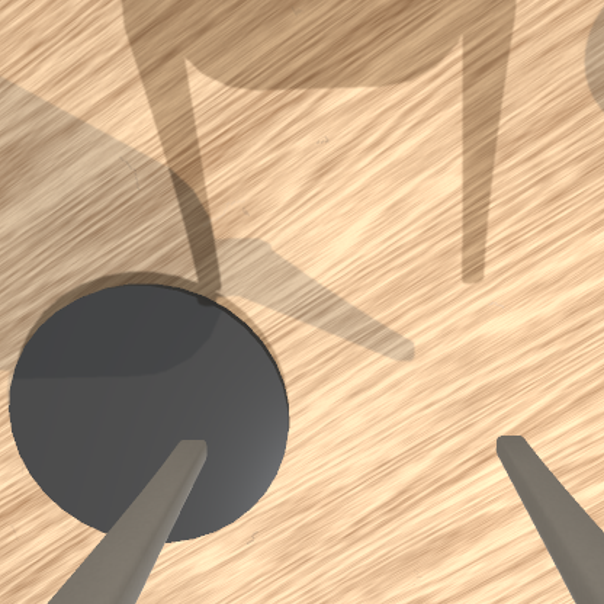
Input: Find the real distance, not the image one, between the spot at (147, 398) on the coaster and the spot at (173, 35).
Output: 0.109 m
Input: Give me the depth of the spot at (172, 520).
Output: 0.105 m
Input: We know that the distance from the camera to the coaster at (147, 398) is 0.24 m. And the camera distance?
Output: 0.24 m
